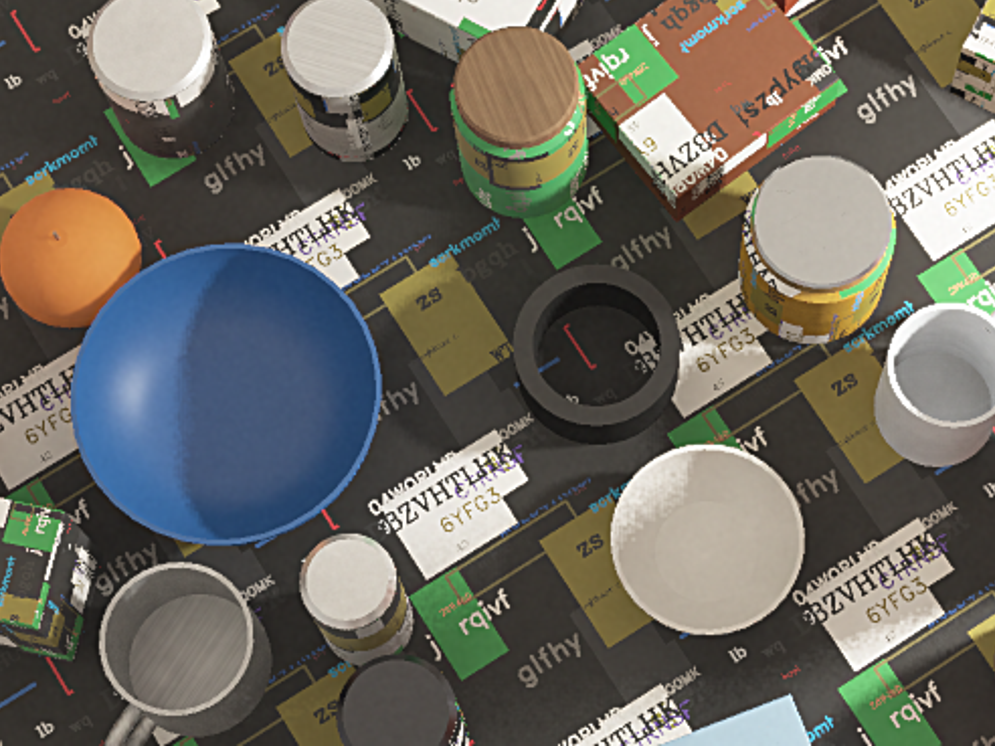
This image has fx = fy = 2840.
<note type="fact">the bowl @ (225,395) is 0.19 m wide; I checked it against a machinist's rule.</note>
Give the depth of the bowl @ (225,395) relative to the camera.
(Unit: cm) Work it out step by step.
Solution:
Physical size ~ 19.0 cm, as given
Edges: (71, 395), (379, 395)
Size in the image = 379 - 71 = 308 px
Distance from the camera = focal length * physical size / size in the image = 2840 * 19.0 / 308 = 175.2 cm
